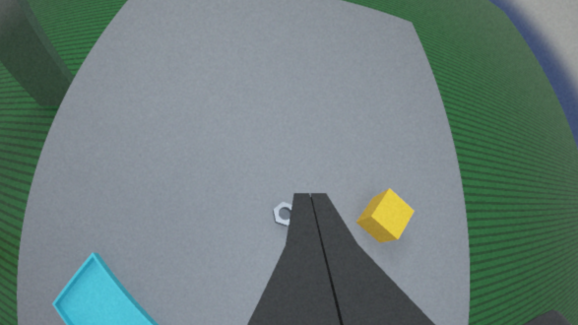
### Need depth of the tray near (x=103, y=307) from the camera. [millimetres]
216 mm

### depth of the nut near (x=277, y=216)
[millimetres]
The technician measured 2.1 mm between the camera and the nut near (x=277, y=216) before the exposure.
2.1 mm can't be right. It looks like about 292 mm.

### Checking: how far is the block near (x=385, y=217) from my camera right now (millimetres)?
278 mm

